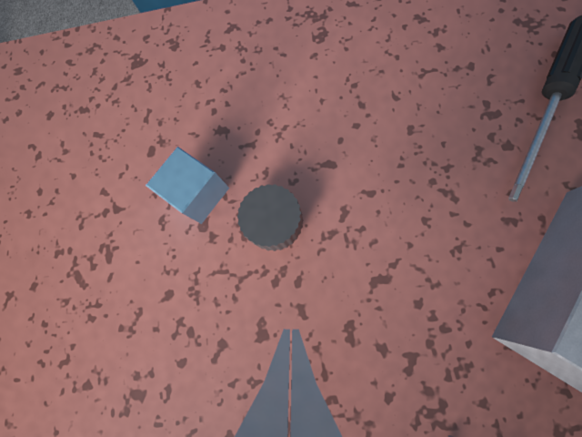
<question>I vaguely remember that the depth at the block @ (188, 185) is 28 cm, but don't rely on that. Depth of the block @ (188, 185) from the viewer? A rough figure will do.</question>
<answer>19 cm</answer>
